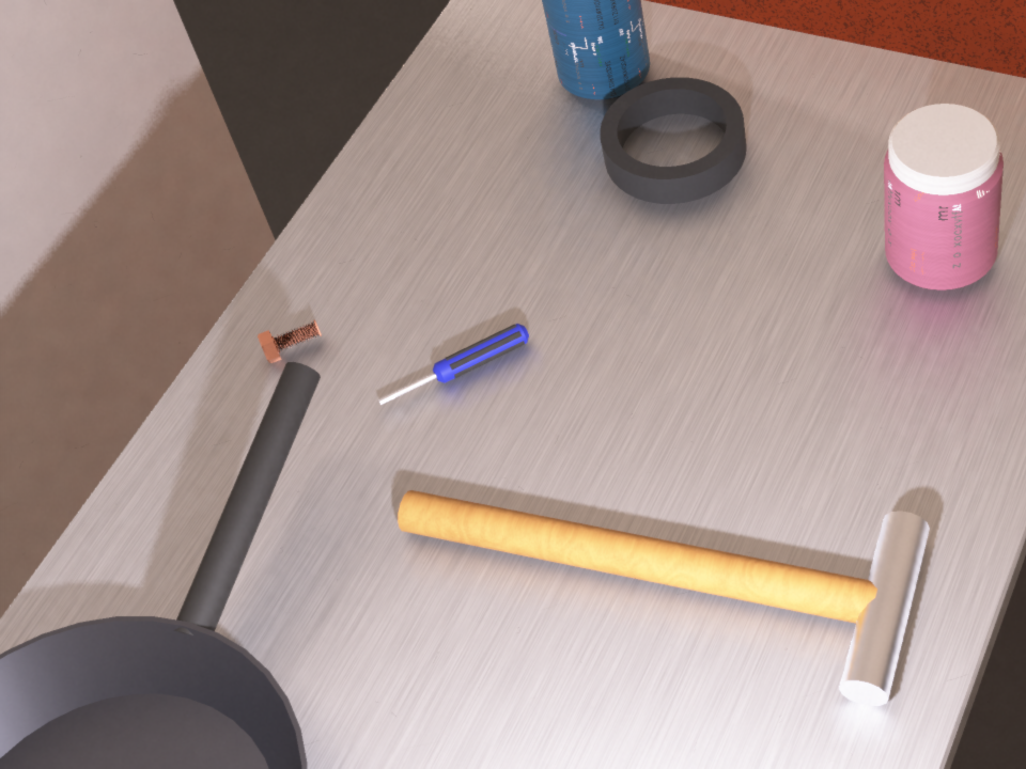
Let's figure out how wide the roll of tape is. That'd be about 9.8 cm.
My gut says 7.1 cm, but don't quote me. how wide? Maybe 9.8 cm.
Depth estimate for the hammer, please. Looks like 96.7 cm.
